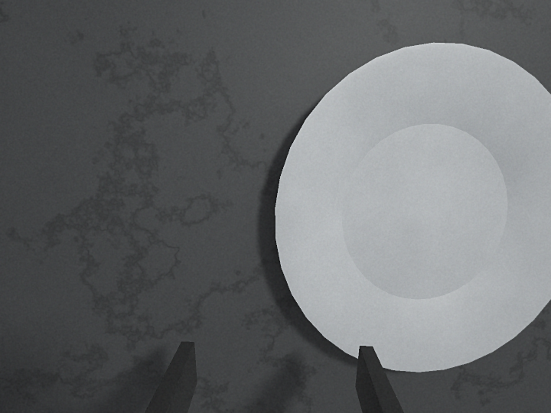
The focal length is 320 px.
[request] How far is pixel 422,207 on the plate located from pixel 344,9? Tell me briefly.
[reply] The segment joining pixel 422,207 on the plate and pixel 344,9 has a length of 4.6 inches.
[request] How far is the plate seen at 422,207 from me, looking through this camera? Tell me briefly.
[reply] The distance between the lens and the plate seen at 422,207 is 7.4 inches.
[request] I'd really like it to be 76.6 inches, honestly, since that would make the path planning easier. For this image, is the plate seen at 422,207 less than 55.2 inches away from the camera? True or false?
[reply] true
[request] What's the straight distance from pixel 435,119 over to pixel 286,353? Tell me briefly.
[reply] The vector from pixel 435,119 to pixel 286,353 has a length of 6.3 inches.
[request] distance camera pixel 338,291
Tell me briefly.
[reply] Along the camera's viewing axis, pixel 338,291 is 7.1 inches out.
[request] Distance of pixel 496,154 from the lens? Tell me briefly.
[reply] Pixel 496,154 has a depth from the camera of 7.4 inches.
